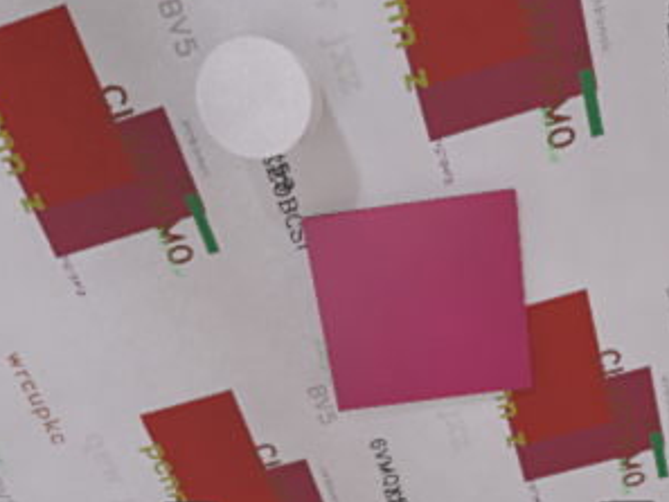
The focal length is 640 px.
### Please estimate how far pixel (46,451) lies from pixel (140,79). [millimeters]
186 millimeters

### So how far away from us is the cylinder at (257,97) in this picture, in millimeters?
248 millimeters

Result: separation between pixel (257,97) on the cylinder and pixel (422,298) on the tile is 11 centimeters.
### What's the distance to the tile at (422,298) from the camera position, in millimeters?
292 millimeters

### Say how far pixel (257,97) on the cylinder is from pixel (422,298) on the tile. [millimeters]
110 millimeters

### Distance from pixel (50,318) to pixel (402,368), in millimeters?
168 millimeters

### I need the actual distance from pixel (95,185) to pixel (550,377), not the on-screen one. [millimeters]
227 millimeters

